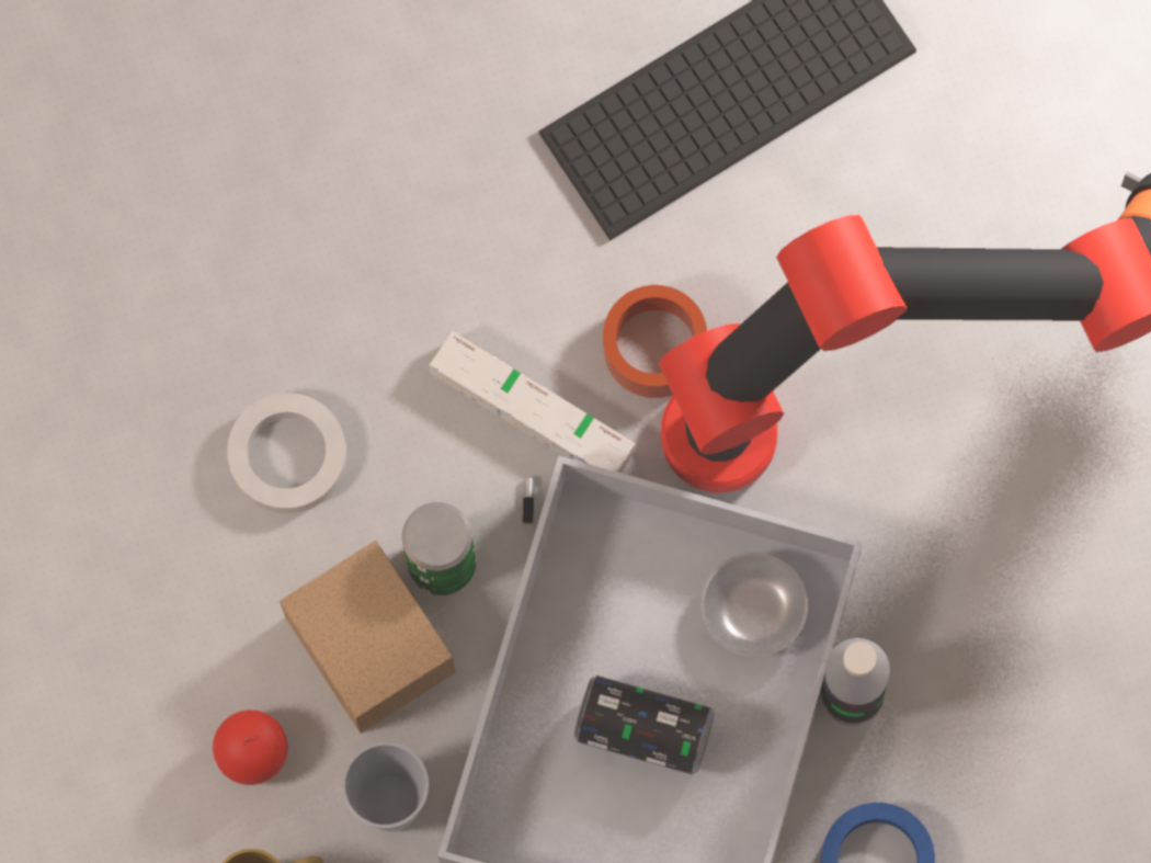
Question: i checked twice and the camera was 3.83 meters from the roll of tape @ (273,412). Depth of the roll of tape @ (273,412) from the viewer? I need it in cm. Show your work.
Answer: Depth = 383.0 cm, as given
Answer: 383.0 cm
